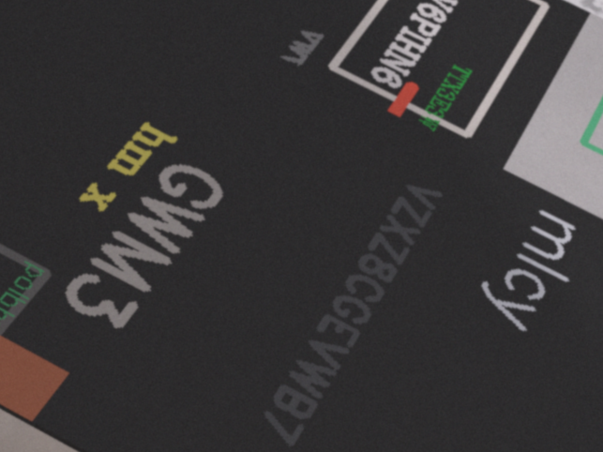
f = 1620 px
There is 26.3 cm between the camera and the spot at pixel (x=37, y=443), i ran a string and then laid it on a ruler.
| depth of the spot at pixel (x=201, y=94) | 31.8 cm. |
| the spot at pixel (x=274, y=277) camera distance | 29 cm. |
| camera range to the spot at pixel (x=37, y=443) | 26.3 cm. |
